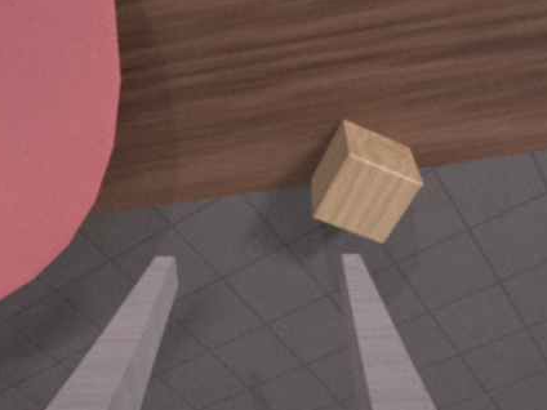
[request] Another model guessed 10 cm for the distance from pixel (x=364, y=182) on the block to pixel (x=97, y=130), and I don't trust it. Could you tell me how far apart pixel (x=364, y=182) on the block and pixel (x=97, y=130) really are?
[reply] 8.6 cm
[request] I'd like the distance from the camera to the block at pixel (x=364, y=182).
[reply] 16.2 cm
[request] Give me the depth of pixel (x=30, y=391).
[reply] 27.2 cm
